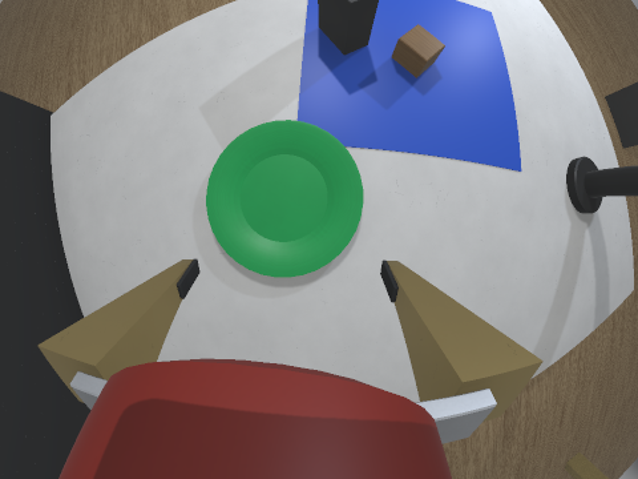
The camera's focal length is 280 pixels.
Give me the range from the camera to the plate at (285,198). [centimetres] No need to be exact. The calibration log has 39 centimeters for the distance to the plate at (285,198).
39 centimeters

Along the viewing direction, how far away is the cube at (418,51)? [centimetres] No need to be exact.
33 centimeters

